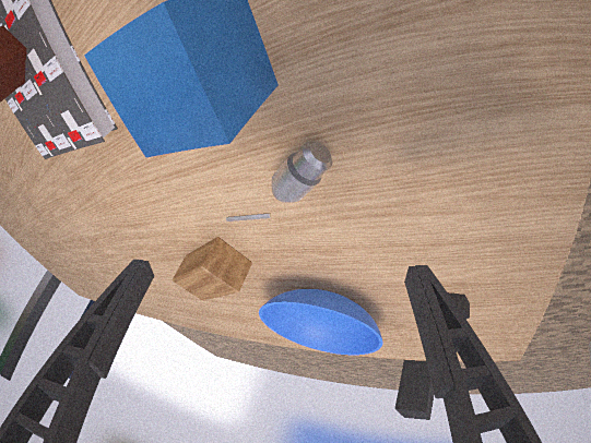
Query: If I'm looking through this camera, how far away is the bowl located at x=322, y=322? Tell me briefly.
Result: I'd say 30.5 cm.
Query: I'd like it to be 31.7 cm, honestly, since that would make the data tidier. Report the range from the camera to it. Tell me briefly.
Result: Looks like 30.5 cm.
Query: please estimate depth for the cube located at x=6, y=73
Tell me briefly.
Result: About 11.9 cm.
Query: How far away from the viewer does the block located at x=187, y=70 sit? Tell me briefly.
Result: Its depth is about 8.2 cm.
